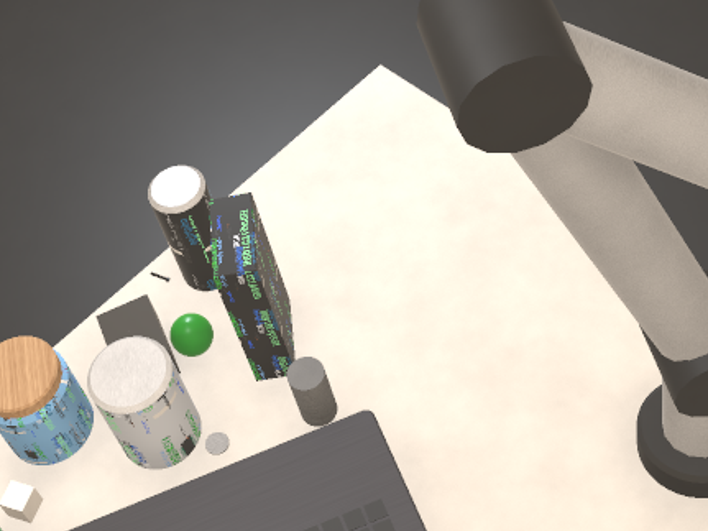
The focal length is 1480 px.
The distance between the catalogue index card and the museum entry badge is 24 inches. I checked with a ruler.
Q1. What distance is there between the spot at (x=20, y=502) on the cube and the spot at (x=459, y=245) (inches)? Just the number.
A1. 18

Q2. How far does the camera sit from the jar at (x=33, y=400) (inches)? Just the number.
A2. 48.6

